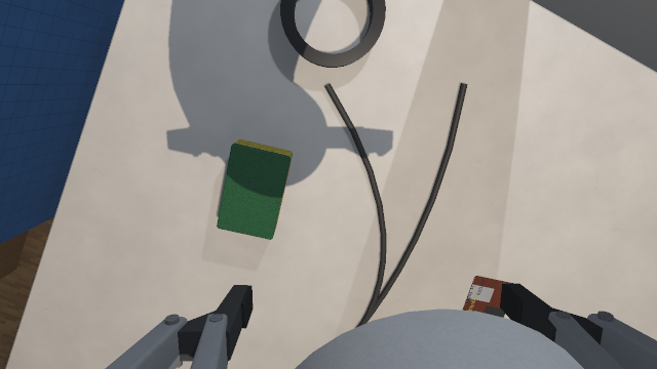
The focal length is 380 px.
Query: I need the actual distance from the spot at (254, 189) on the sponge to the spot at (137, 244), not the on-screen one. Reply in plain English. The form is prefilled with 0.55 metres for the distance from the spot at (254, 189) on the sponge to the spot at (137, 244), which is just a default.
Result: Between the spot at (254, 189) on the sponge and the spot at (137, 244), the distance is 0.167 metres.
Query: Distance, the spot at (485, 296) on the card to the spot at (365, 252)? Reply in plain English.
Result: Measured in 3D, the distance from the spot at (485, 296) on the card to the spot at (365, 252) is 0.16 metres.
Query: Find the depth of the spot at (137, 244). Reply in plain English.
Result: The spot at (137, 244) is at a depth of 0.439 metres.
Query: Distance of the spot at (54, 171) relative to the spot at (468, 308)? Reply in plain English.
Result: The Euclidean distance from the spot at (468, 308) to the spot at (54, 171) measures 0.802 metres.
